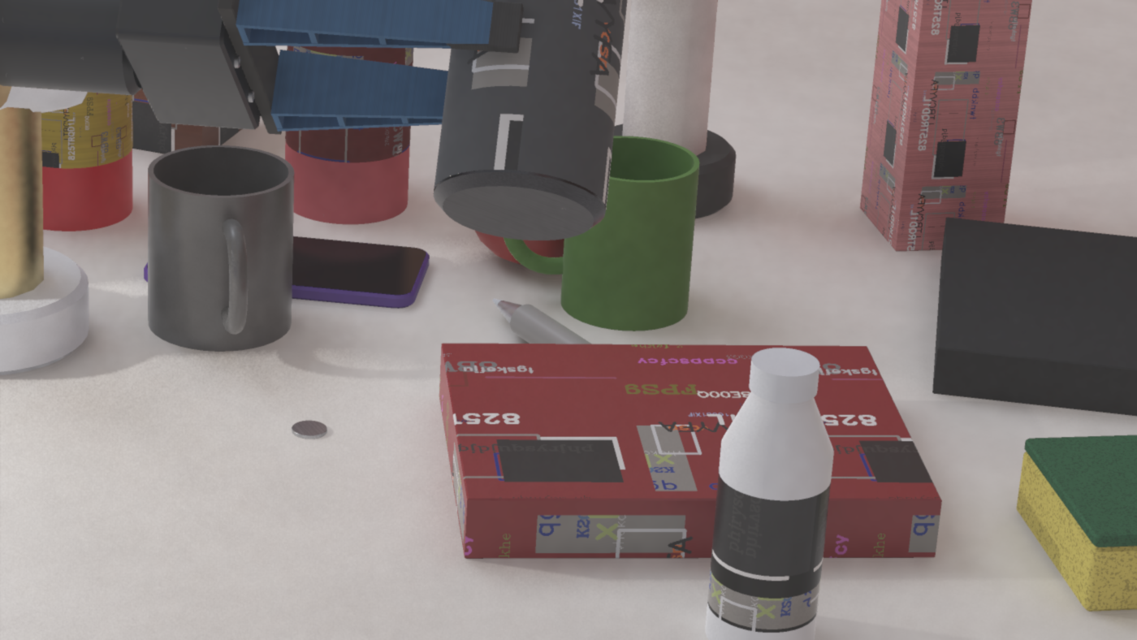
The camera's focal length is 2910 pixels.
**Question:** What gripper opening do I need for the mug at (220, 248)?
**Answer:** 0.08 metres

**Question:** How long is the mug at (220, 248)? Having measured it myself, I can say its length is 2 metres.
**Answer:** 2 metres can't be right. It looks like about 0.12 metres.

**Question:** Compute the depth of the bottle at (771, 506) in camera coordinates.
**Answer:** 1.28 metres

